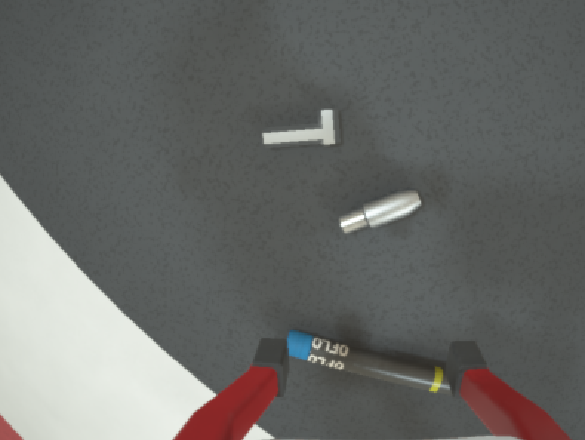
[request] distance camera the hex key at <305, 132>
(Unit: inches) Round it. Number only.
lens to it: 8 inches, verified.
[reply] 8
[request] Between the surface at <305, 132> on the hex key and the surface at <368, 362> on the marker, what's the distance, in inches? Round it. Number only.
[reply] 5
